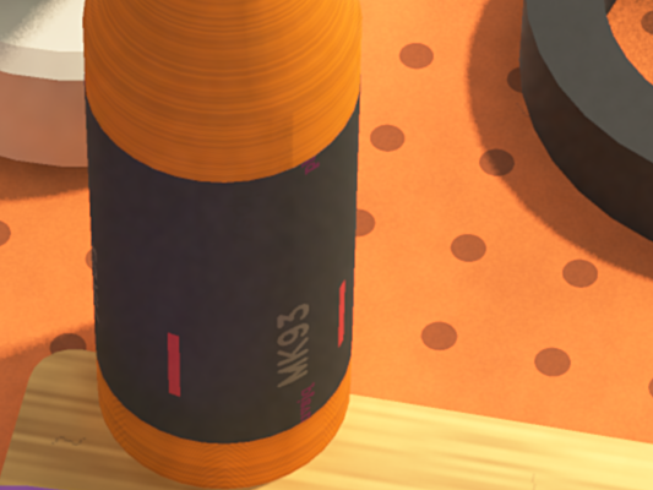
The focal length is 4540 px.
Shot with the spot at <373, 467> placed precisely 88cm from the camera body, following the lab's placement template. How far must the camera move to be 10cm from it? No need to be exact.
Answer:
It works out to 78cm.
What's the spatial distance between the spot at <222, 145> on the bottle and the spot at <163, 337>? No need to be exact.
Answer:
Straight line: 6cm.
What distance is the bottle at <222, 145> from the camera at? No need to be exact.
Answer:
The camera is 79cm from the bottle at <222, 145>.
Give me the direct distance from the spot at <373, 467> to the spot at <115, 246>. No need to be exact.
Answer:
I get 8cm.
